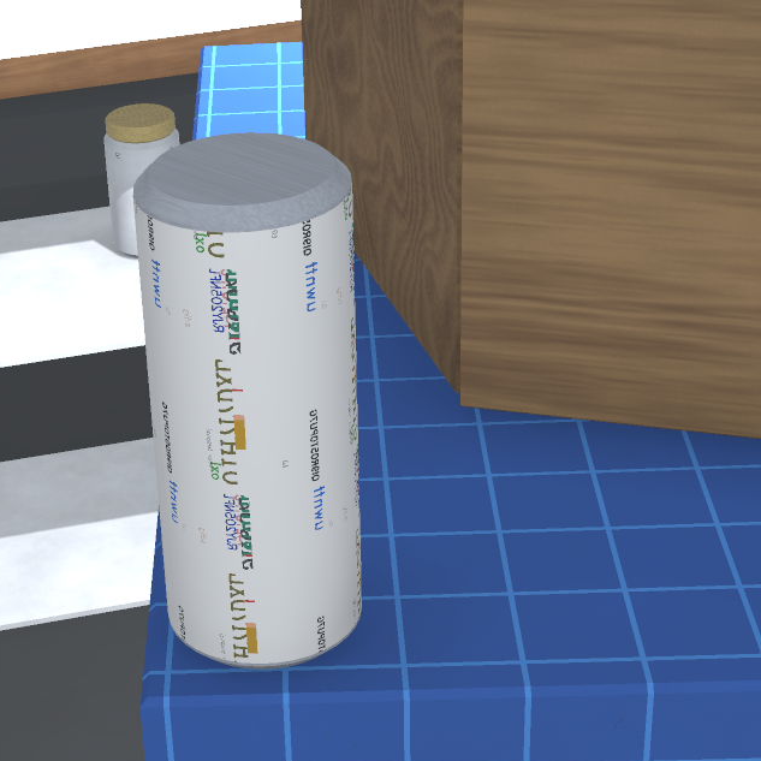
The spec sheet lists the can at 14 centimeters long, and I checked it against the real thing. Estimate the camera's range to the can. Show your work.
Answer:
Actual size ≈ 14.0 cm (as stated)
Edges: (240, 134), (263, 668)
Size in pixels = √((263 - 240)² + (668 - 134)²) = 534 px
Focal length ≈ 1950 px
Distance = focal length × actual size / size in pixels = 1950 × 14.0 / 534 = 51.1 cm
